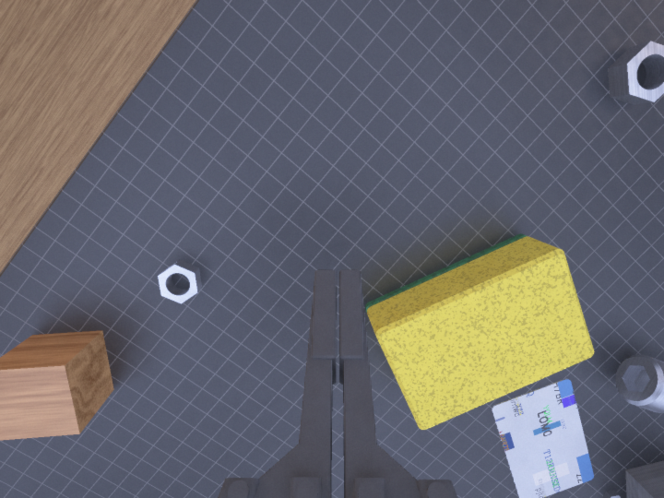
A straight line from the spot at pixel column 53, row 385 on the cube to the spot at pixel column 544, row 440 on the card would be 0.294 m long.
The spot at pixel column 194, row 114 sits 0.206 m from the camera.
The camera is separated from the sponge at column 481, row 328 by 0.205 m.
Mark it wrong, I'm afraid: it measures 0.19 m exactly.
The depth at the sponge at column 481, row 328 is 0.19 m.
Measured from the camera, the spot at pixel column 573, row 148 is 0.209 m away.
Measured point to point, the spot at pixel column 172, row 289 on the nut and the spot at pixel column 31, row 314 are 0.075 m apart.
